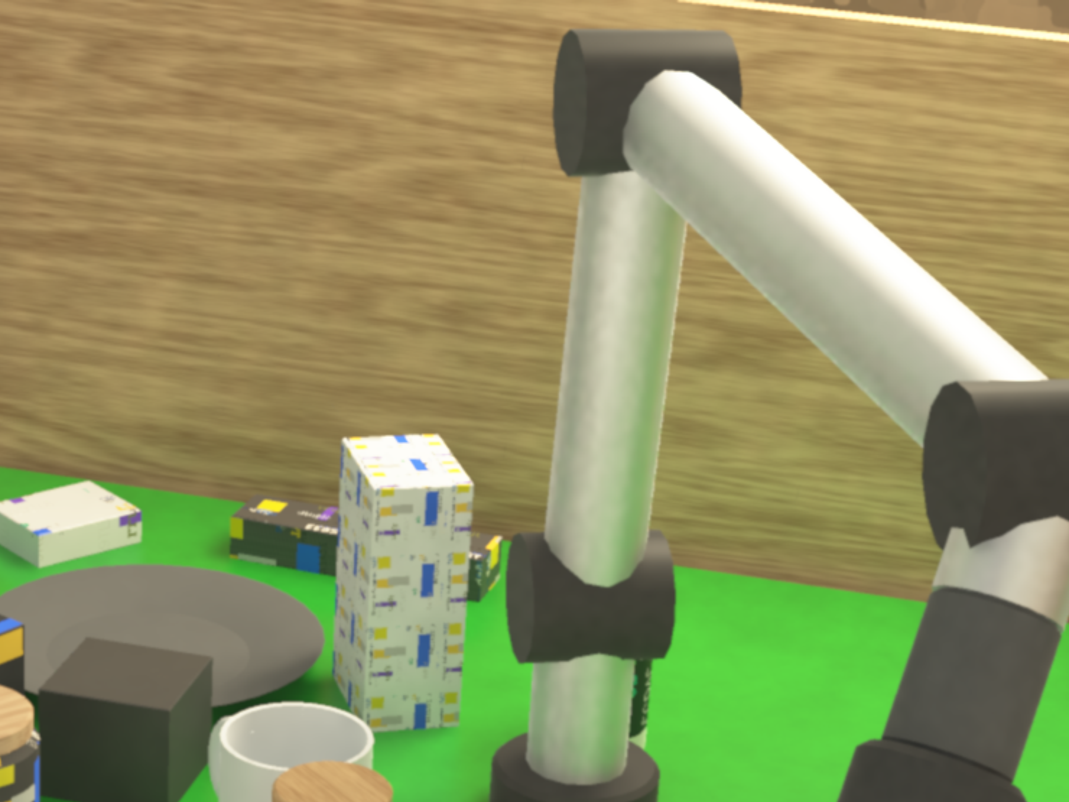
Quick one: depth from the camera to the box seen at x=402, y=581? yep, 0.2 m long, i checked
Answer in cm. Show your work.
Physical size ≈ 20.0 cm (from the question)
Opposite edges: (396, 730), (408, 436)
Apparent size = √((408 - 396)² + (730 - 436)²) = 294 px
Focal length ≈ 2900 px
Depth = focal length × physical size / apparent size = 2900 × 20.0 / 294 = 197.3 cm
